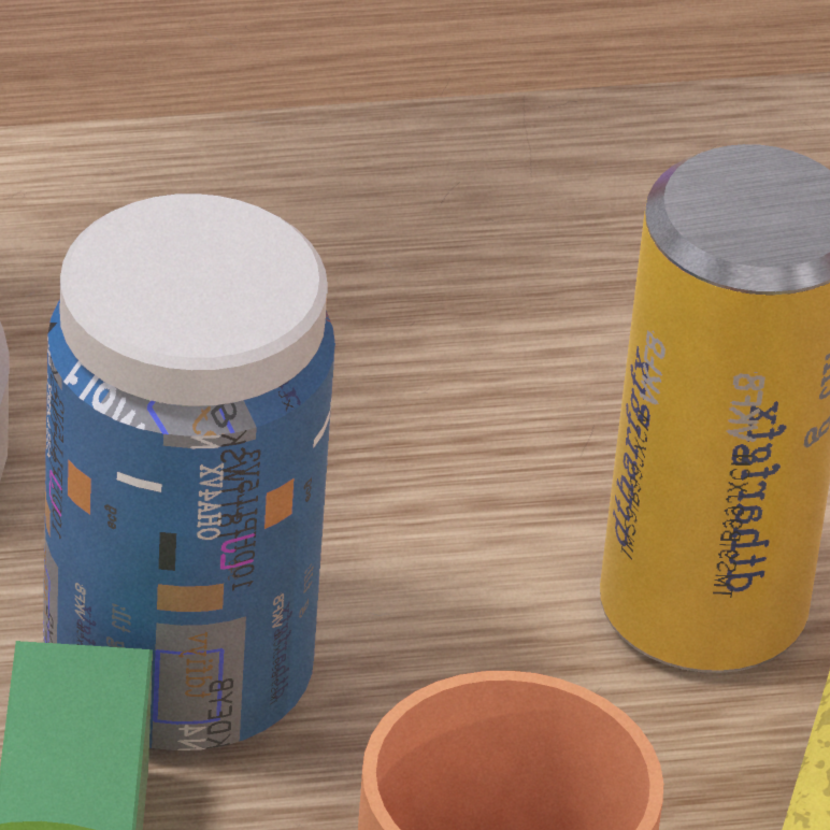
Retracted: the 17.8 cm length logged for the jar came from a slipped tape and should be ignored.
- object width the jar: 6.7 cm.
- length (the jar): 13.9 cm.
